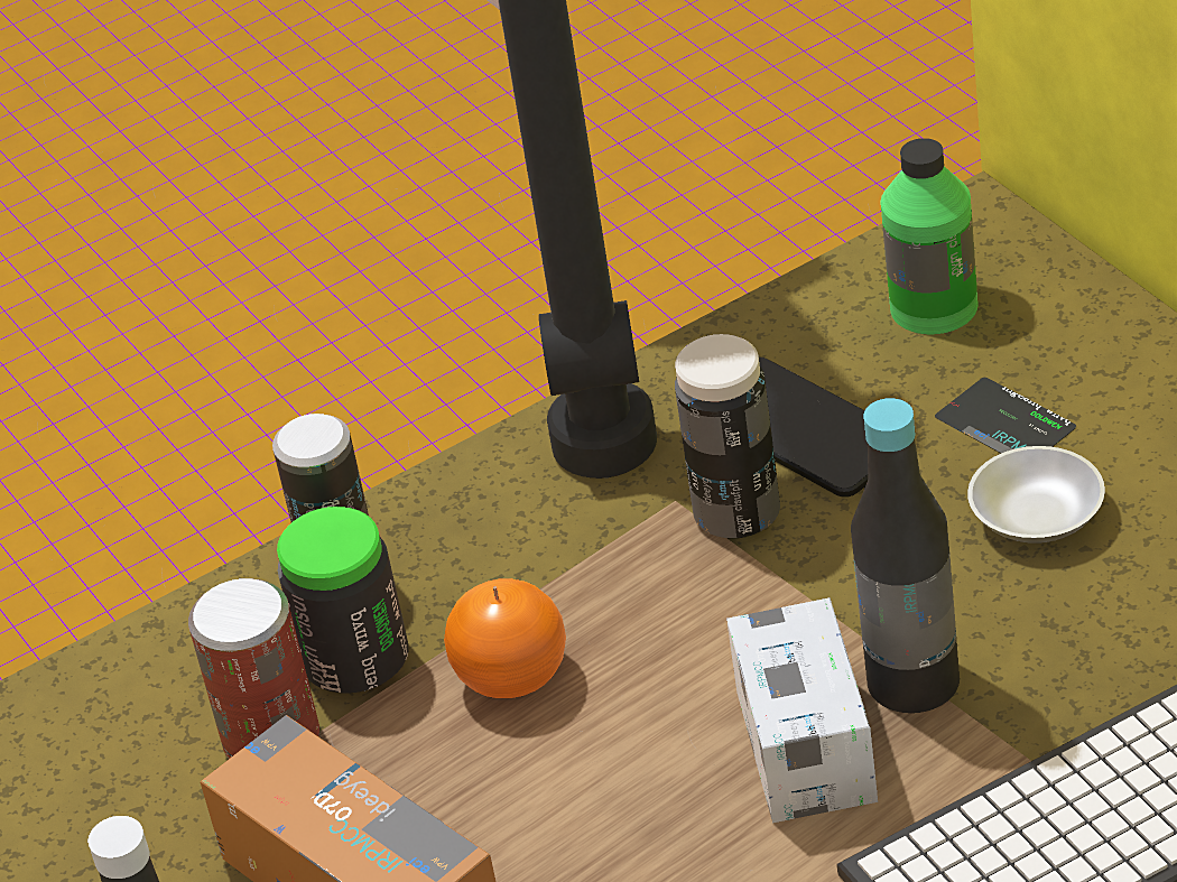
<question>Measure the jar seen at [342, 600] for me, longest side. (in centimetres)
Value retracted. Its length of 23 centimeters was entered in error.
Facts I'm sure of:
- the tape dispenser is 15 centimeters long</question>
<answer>about 13 centimeters</answer>
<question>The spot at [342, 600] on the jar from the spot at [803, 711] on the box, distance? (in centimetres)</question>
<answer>about 32 centimeters</answer>
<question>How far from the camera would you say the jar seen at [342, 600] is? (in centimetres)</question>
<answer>about 229 centimeters</answer>
